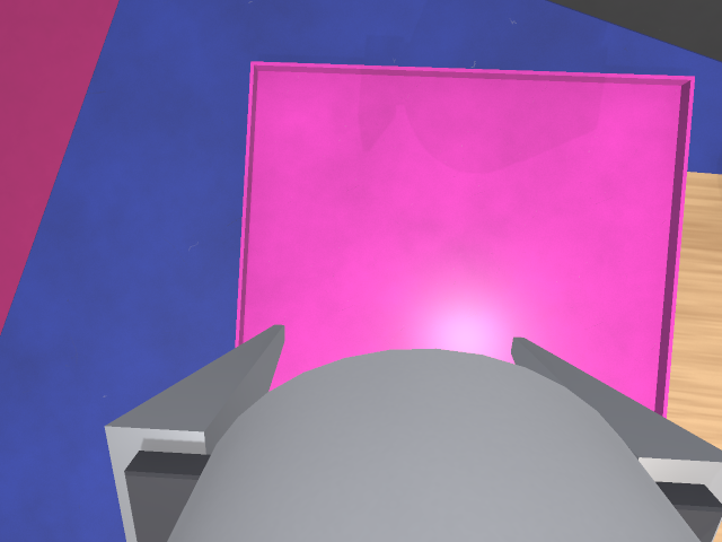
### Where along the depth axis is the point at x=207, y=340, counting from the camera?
I'd say 28.1 centimeters.

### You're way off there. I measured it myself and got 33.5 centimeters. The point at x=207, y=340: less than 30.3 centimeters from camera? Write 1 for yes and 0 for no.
0

